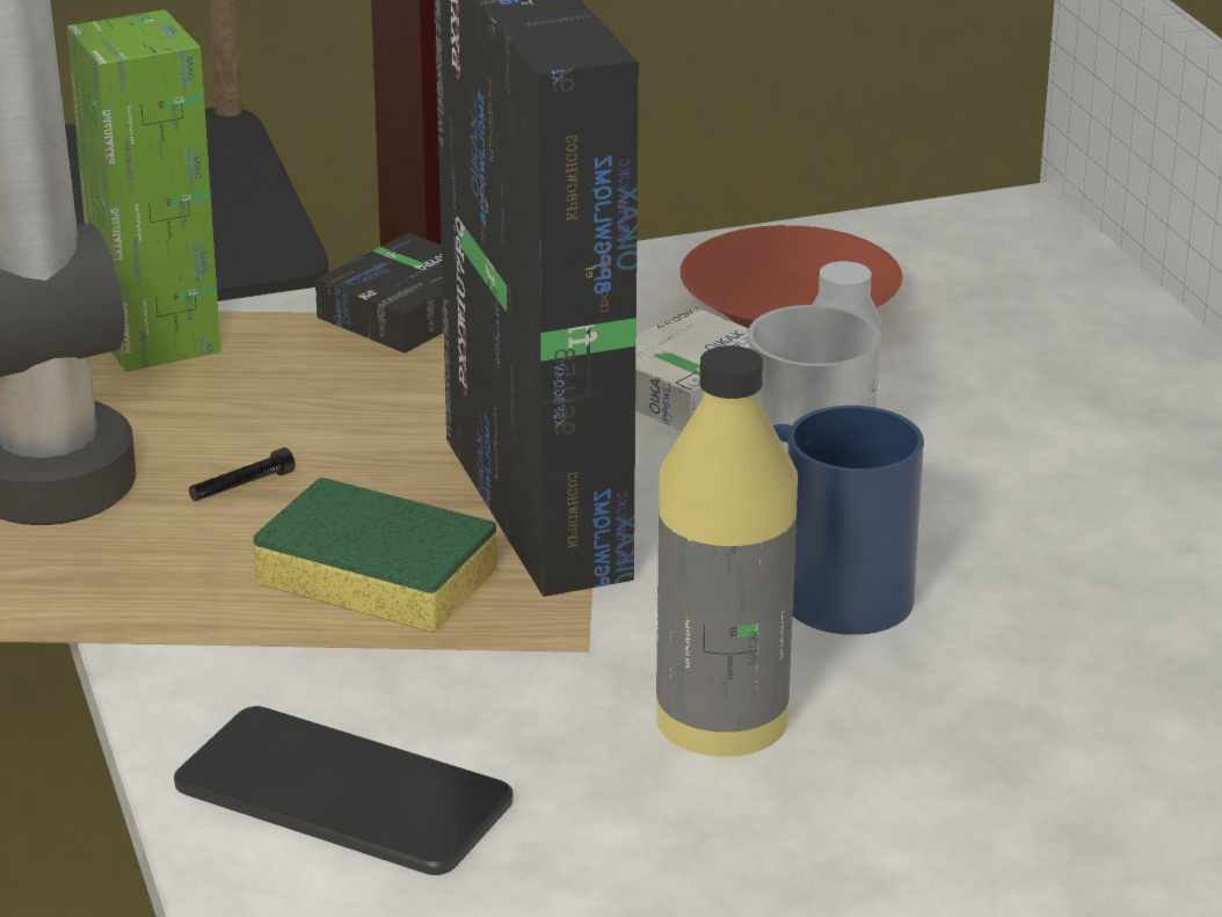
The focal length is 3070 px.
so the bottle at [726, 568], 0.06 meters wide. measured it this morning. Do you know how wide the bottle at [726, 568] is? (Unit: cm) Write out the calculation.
True size: about 6.0 cm (your figure)
There's nothing to calculate: the width is 6.0 cm.
